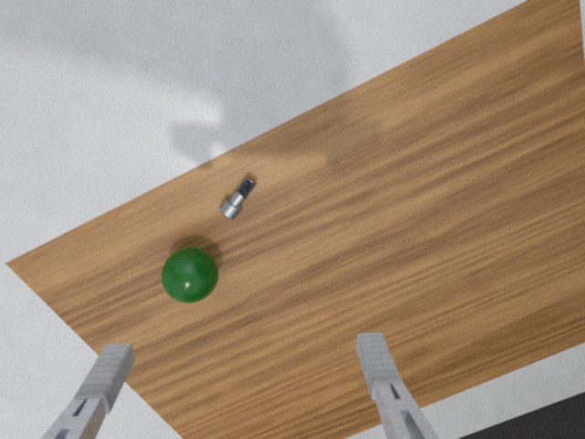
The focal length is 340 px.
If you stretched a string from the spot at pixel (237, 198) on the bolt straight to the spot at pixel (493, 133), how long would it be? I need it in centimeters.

It's about 20.3 centimeters.

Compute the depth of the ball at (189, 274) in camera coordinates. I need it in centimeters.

About 24.4 centimeters.

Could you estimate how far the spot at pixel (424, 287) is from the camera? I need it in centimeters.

It's about 32 centimeters away.

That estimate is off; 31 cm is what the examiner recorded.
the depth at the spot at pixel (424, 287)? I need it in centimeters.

Based on your figure, 31 centimeters.

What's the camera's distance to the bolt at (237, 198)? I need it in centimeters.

That's 24.5 centimeters.

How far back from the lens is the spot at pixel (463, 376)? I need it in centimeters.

The depth is 36.4 centimeters.

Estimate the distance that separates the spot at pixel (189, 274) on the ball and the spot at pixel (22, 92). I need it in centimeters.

15.5 centimeters

